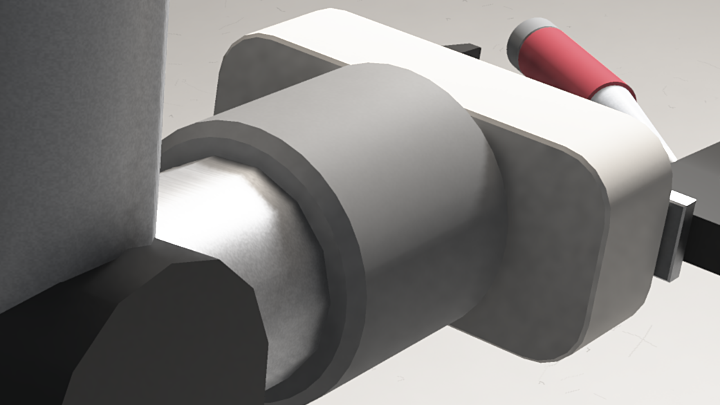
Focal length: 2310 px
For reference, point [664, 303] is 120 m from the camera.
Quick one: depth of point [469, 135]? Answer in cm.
52.4cm.
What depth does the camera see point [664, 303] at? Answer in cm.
120 m can't be right. It looks like about 118.6cm.
